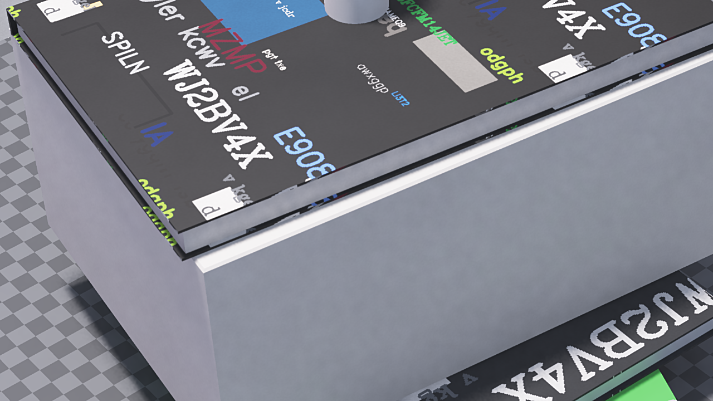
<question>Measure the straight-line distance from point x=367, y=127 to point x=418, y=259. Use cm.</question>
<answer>4.7 centimeters.</answer>
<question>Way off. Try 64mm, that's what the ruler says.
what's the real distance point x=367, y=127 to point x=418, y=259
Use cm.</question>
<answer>6.4 centimeters.</answer>
